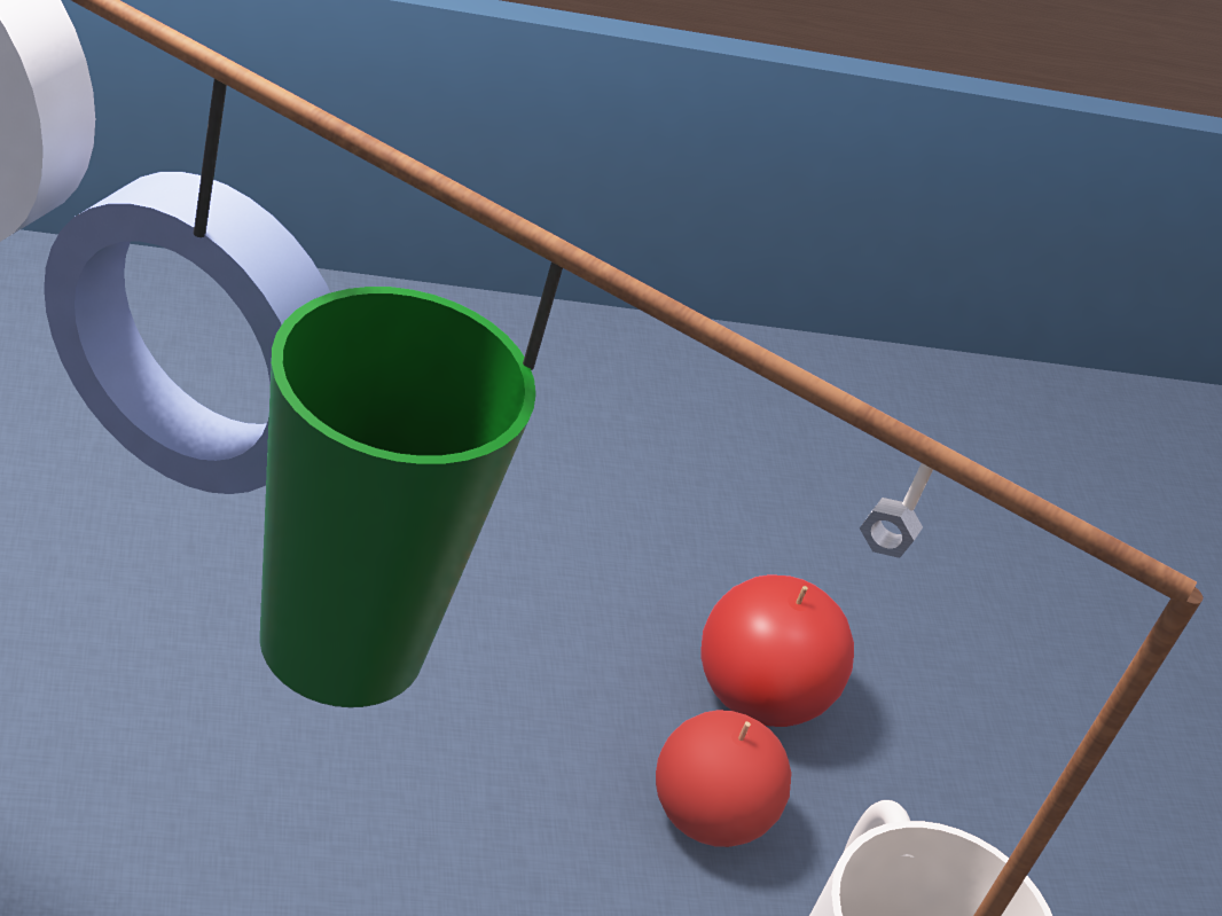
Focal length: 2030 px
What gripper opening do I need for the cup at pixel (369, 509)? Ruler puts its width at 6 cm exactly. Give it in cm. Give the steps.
Real size = 6.0 cm (from the question)
Answer: 6.0 cm
